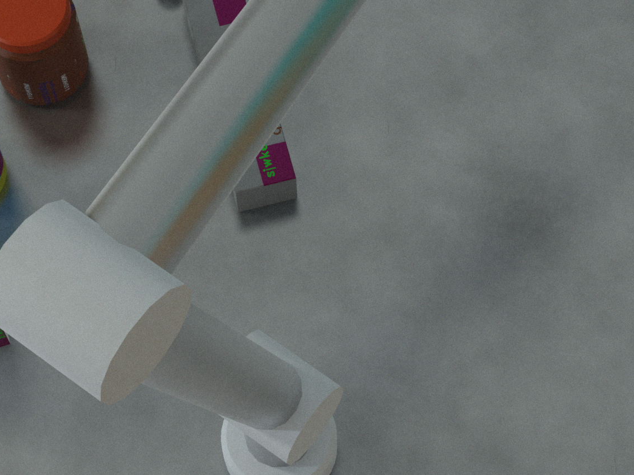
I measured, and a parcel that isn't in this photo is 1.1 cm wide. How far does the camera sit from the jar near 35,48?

131.8 cm, roughly.

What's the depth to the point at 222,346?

Approximately 92.3 cm.

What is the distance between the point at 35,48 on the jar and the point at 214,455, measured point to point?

Close to 33 cm.

